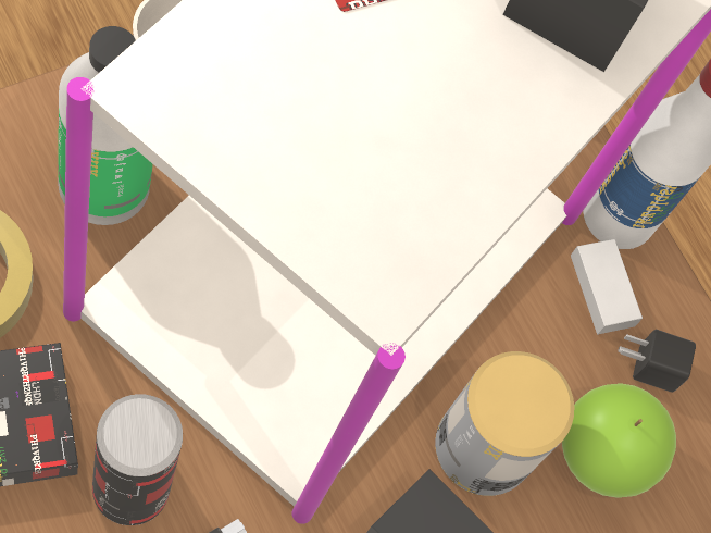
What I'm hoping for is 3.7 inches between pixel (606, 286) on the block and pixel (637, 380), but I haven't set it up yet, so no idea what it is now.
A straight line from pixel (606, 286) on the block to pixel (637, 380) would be 2.9 inches long.
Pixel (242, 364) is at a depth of 45.4 inches.
